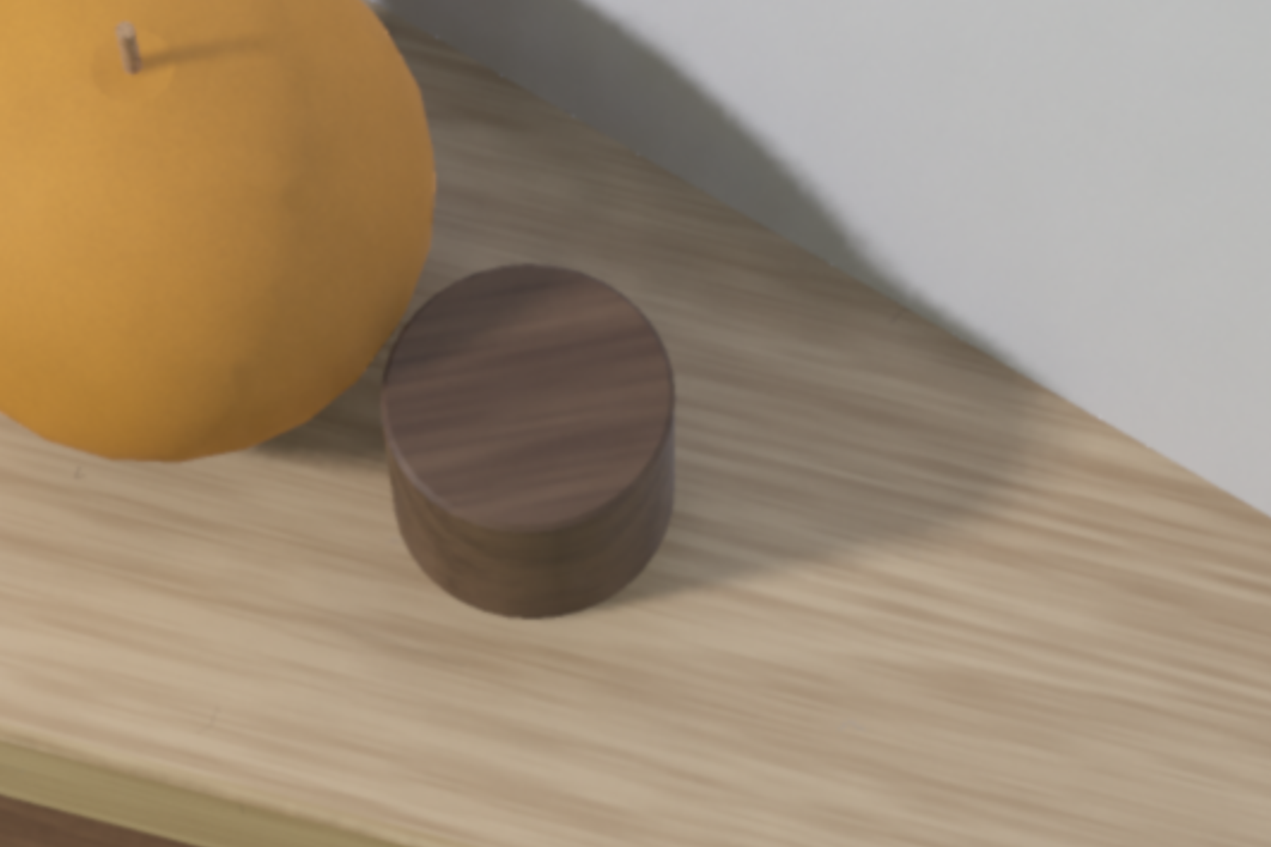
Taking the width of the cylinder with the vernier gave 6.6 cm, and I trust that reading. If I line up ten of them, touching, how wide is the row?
66 cm

